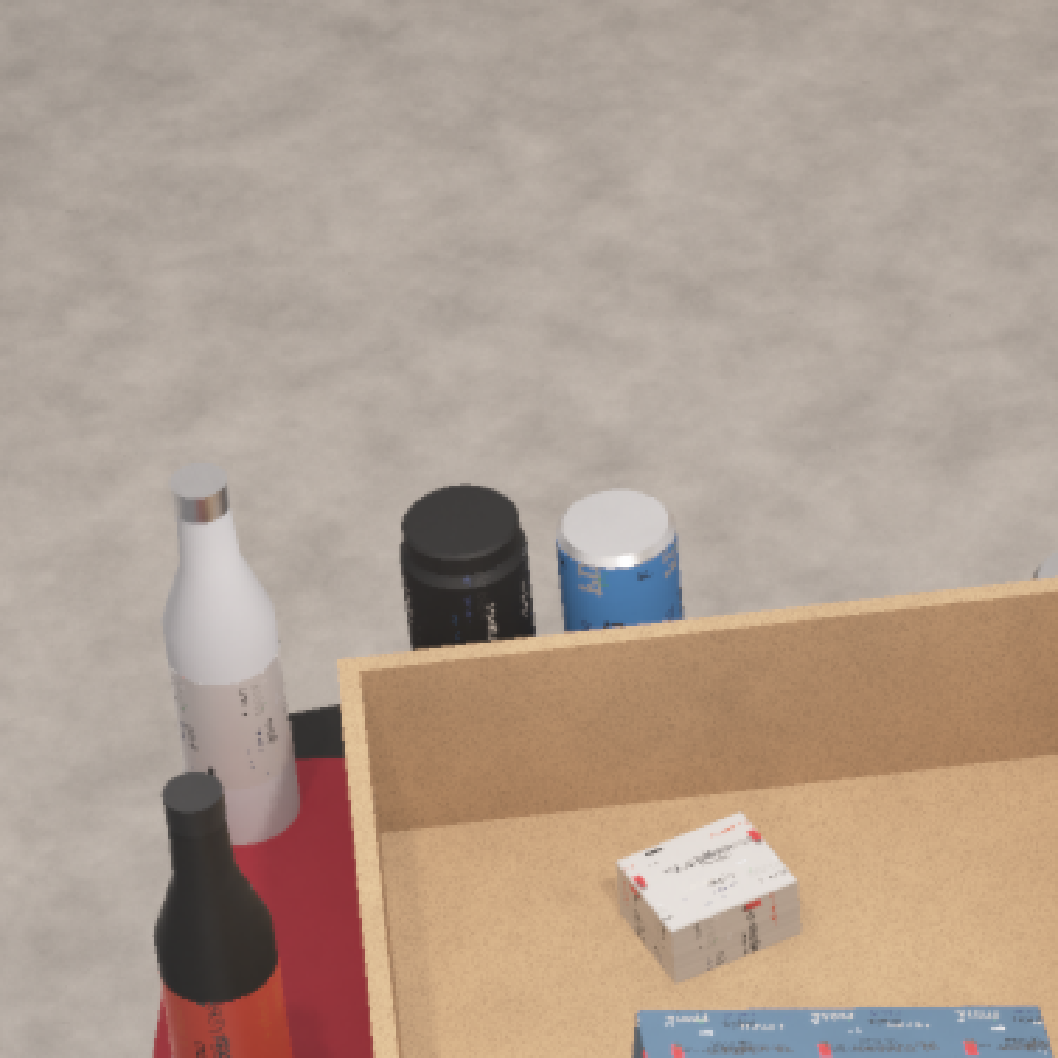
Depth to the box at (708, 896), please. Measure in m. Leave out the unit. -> 3.12
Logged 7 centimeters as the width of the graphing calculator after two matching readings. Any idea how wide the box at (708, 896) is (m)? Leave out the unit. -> 0.09
